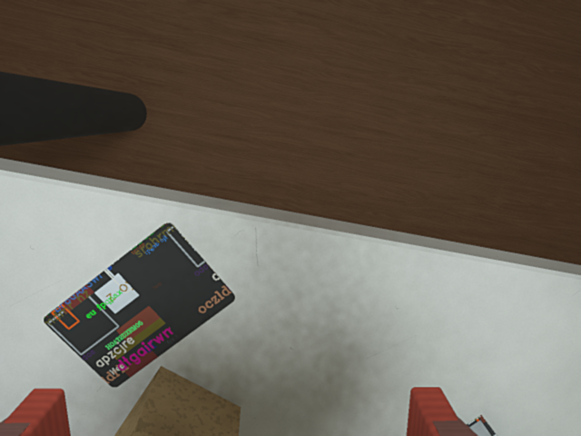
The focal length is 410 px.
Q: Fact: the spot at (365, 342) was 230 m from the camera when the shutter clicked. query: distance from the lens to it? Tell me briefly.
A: I think there's been a mix-up: it looks like 227mm, not 230 m.
